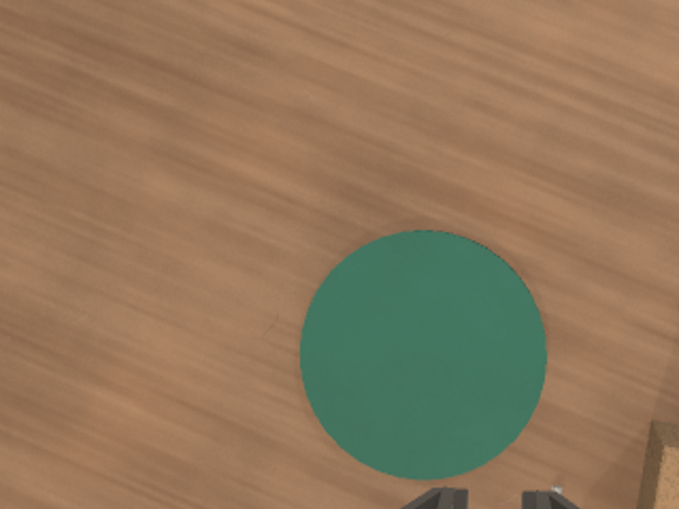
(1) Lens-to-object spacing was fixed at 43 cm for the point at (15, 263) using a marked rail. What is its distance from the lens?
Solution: 43 cm
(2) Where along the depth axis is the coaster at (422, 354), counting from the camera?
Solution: 38.3 cm
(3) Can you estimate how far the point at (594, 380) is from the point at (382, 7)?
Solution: 19.7 cm
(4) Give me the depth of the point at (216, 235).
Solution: 40.6 cm
